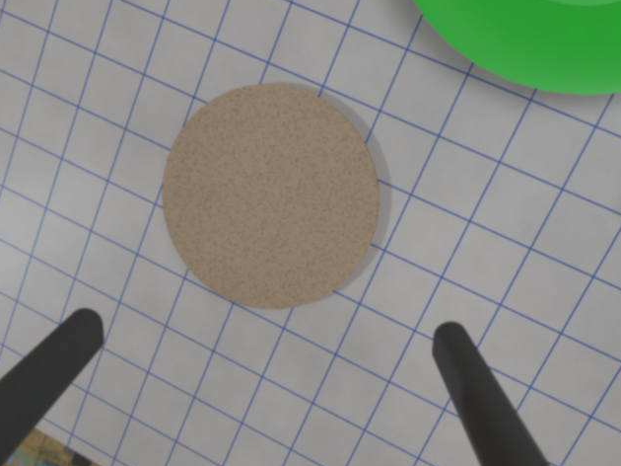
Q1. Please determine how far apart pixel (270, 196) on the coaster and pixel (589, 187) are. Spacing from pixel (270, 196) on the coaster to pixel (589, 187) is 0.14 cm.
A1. I think there's been a mix-up: it looks like 13 cm, not 0.14 cm.

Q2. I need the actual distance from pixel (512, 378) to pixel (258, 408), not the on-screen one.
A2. Roughly 11.6 cm.

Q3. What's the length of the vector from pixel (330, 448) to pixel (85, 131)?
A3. Just about 18.9 cm.

